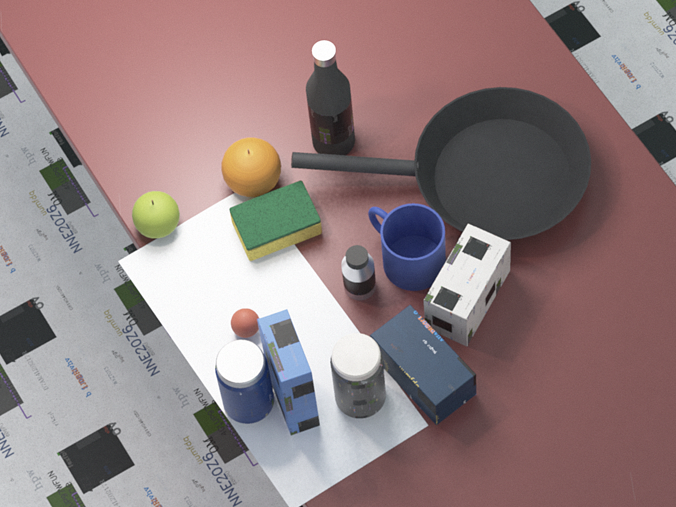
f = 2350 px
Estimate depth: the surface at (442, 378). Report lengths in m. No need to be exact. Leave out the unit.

3

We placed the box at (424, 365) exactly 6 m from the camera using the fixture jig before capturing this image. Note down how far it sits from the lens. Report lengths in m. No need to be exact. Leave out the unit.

6

